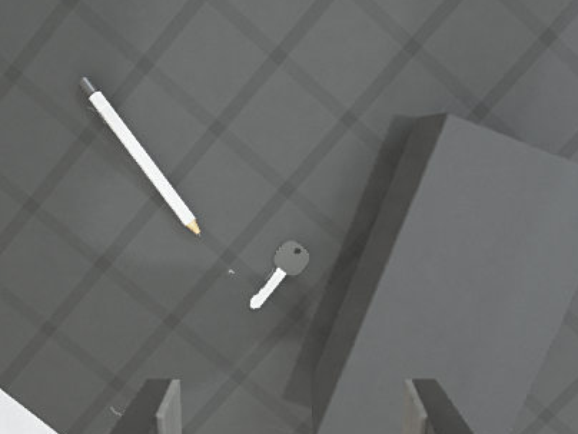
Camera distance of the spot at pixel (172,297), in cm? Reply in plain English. It's 34 centimetres away.
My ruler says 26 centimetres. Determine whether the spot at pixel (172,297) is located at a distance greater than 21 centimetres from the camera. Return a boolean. True
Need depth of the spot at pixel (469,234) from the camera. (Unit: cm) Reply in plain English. 20 centimetres.
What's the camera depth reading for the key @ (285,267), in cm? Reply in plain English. 25 centimetres from the camera.
